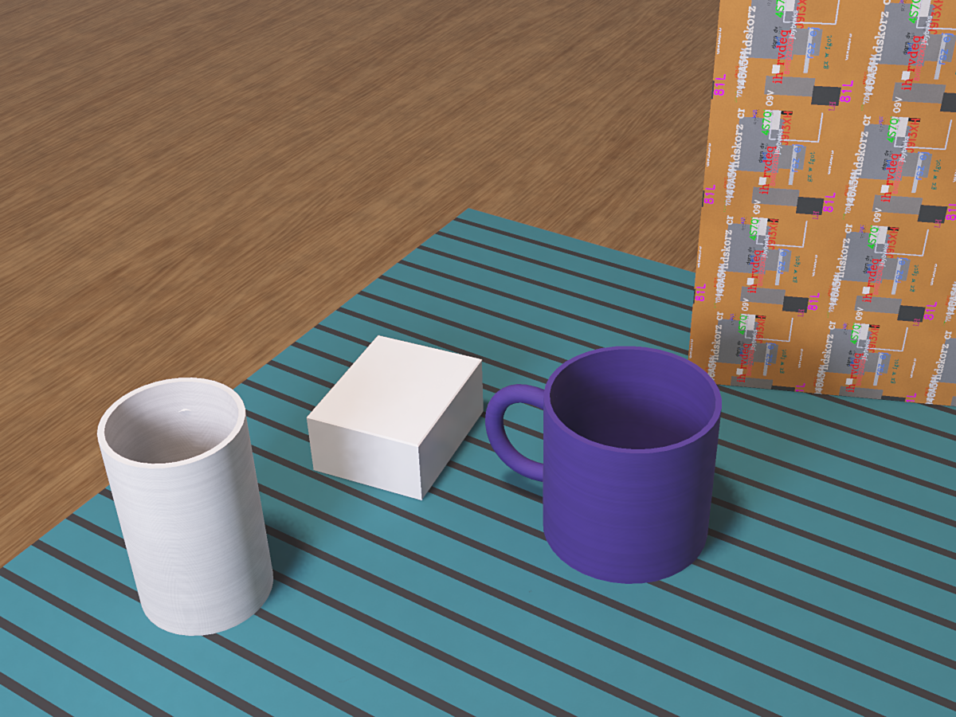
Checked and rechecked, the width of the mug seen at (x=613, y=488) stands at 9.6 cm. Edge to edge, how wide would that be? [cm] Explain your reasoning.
True size = 9.6 cm (given)
There's nothing to calculate: the width is 9.6 cm.
